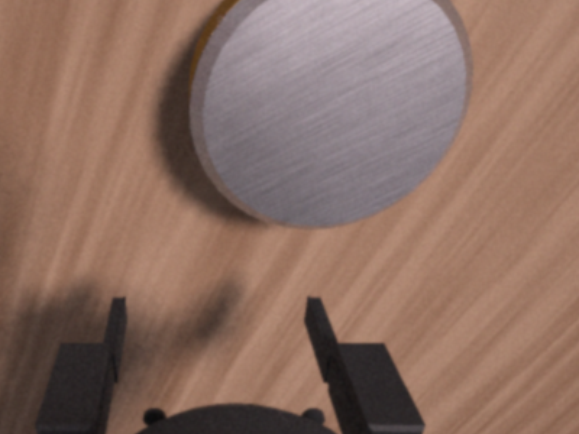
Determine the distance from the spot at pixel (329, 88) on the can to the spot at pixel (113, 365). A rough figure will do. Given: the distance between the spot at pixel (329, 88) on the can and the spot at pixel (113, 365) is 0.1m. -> 0.1m
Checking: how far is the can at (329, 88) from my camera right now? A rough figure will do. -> ~0.15m
